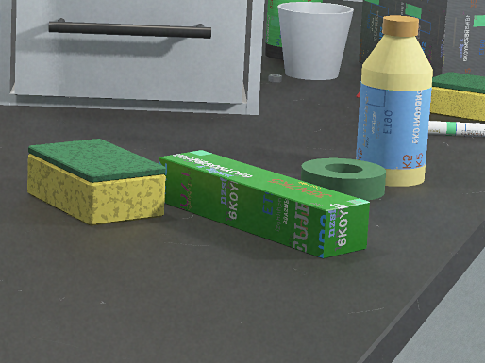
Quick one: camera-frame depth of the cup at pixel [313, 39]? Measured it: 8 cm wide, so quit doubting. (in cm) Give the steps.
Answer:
True span = 8.0 cm (as stated)
Edge pixels: (281, 41), (345, 41)
Apparent span = 345 - 281 = 64 px
Focal length ≈ 1760 px
Depth = focal length * true span / apparent span = 1760 * 8.0 / 64 = 220.0 cm
